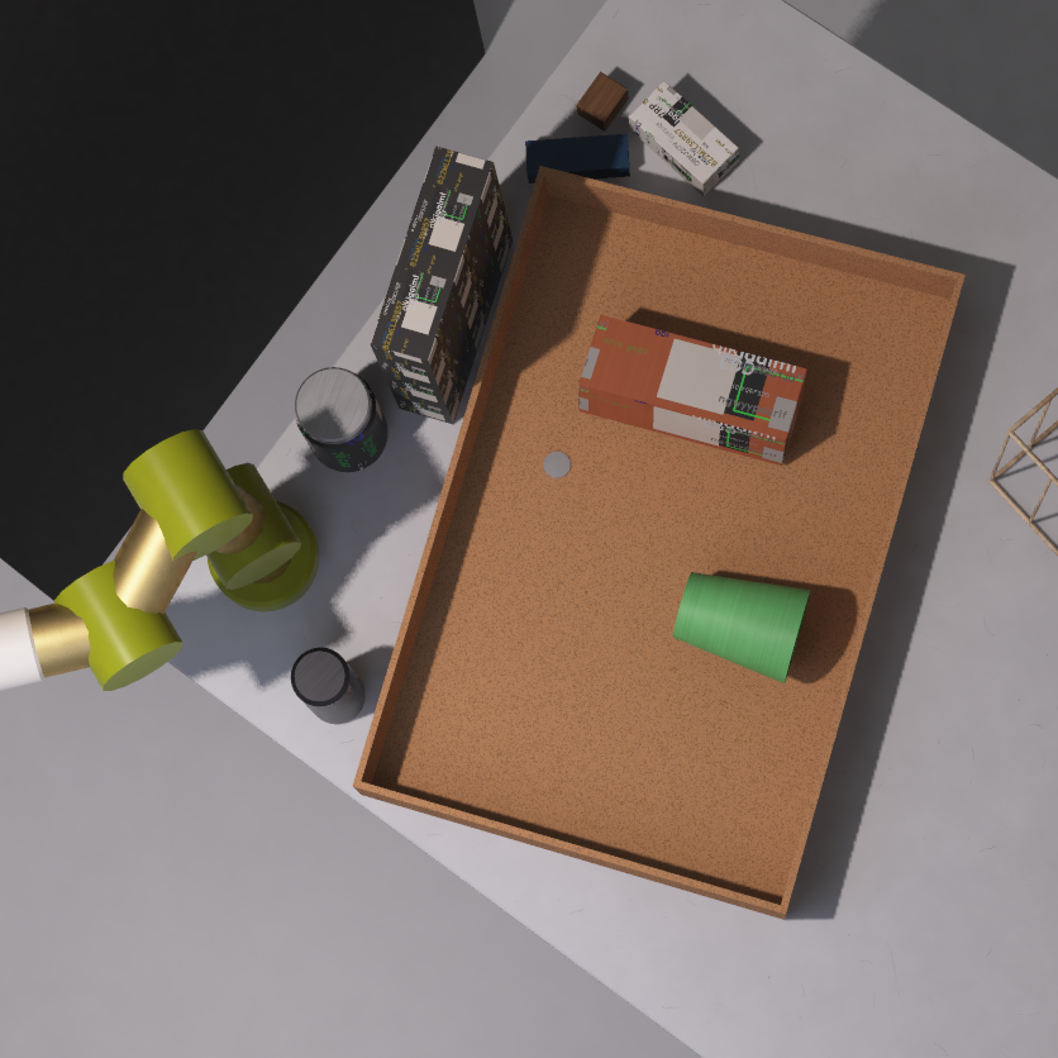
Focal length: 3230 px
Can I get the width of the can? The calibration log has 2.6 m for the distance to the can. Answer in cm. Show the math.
Depth ≈ 260.0 cm (your figure)
Edge pixels: (307, 706), (349, 665)
Span in pixels = √((349 − 307)² + (706 − 665)²) = 59 px
Real span = depth × span in pixels / focal length = 260.0 × 59 / 3230 = 4.7 cm
